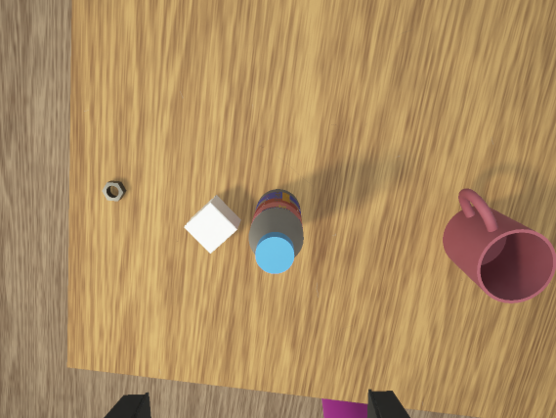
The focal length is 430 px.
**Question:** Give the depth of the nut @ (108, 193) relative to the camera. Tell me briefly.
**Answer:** It's roughly 45.6 cm from the lens.

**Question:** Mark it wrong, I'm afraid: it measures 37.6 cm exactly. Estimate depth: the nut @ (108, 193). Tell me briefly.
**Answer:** 37.6 cm.

